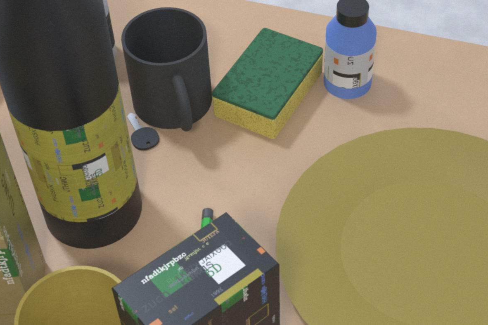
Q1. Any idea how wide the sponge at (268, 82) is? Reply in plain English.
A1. 7.4 cm wide.

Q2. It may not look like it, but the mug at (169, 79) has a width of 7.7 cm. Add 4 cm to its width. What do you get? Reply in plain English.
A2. That comes to 11.7 cm.

